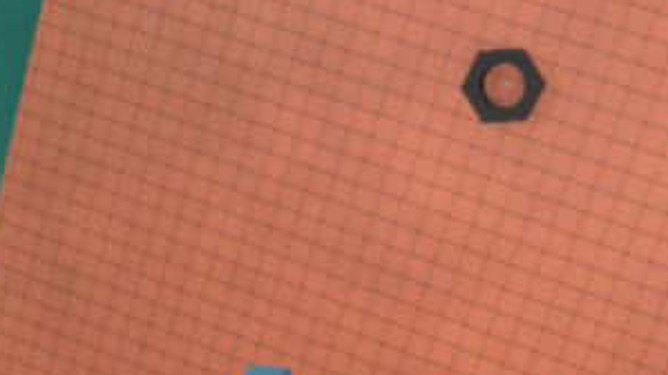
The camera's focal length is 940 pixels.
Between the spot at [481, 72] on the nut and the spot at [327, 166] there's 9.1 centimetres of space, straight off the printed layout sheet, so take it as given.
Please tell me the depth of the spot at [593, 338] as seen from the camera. roughly 42.6 centimetres
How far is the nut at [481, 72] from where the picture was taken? roughly 41 centimetres
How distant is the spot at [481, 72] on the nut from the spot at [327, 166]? 9.1 centimetres
